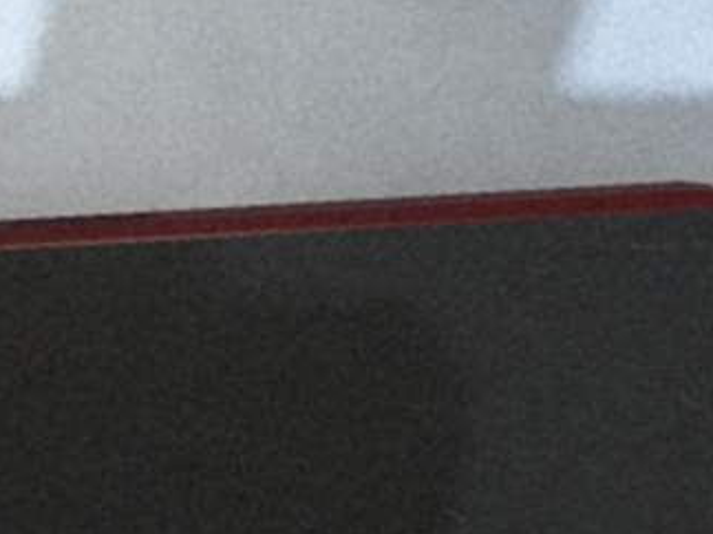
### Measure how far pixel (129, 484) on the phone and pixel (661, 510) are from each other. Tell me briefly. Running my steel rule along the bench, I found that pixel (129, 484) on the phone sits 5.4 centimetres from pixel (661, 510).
Straight-line distance, pixel (129, 484) on the phone to pixel (661, 510): 5.4 centimetres.

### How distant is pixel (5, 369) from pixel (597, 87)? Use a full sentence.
As the crow flies, pixel (597, 87) to pixel (5, 369) is 6.5 centimetres.

